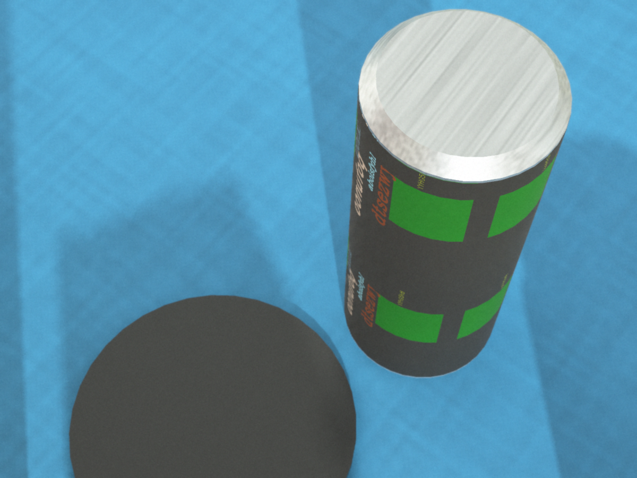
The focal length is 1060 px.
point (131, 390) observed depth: 0.36 m
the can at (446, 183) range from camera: 0.25 m
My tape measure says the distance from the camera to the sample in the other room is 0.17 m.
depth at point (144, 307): 0.38 m
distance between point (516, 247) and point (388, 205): 0.05 m
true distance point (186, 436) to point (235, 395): 0.02 m
